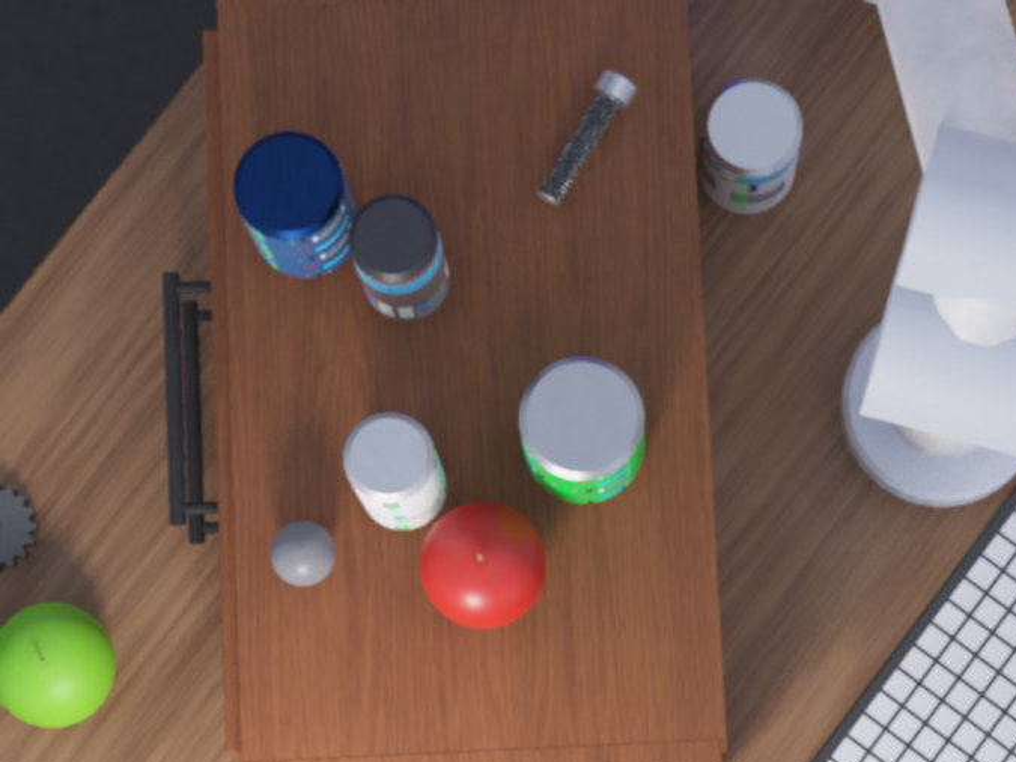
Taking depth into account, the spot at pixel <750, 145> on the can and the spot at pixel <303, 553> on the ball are 0.42 m apart.
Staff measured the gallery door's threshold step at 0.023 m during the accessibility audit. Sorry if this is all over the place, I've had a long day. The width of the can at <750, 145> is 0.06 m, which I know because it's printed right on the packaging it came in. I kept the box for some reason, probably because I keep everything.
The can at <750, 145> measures 0.06 m across.
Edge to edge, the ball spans 0.04 m.
